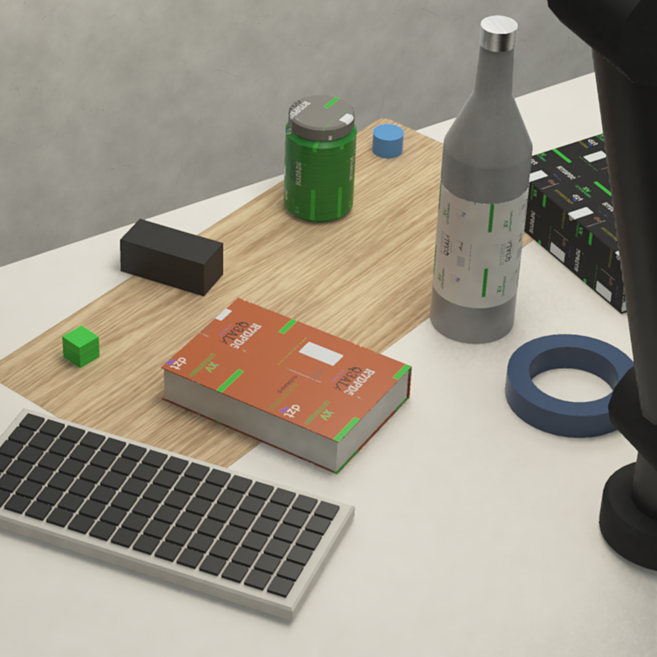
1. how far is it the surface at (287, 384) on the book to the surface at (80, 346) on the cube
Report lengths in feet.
I get 0.6 feet.
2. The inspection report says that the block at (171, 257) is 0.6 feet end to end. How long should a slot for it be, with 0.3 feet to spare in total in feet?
It works out to 0.9 feet.
